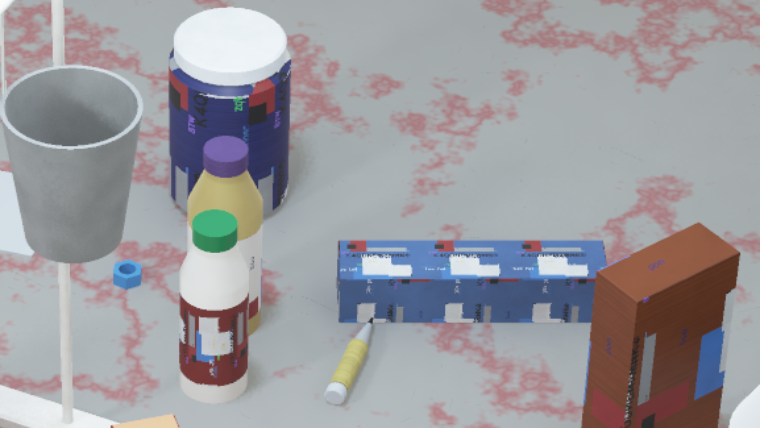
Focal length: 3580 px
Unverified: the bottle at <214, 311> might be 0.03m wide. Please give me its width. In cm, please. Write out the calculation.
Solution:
Distance from the camera ≈ 238.5 cm
Edges: (179, 306), (248, 306)
Size in pixels = 248 - 179 = 69 px
True size = distance from the camera * size in pixels / focal length = 238.5 * 69 / 3580 = 4.6 cm
